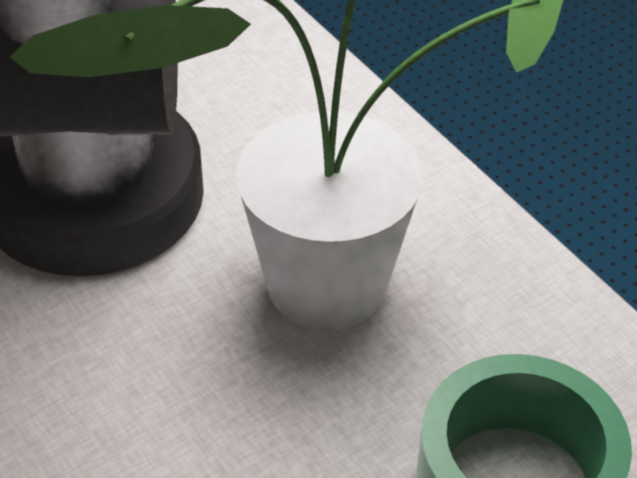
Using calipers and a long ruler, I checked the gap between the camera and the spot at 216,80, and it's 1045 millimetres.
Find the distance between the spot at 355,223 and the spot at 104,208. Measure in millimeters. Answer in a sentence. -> The segment joining the spot at 355,223 and the spot at 104,208 has a length of 196 millimetres.
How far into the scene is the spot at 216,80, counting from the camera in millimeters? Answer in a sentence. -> The camera depth at the spot at 216,80 is 1045 millimetres.
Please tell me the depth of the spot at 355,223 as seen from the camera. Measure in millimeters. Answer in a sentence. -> The spot at 355,223 has a depth from the camera of 787 millimetres.
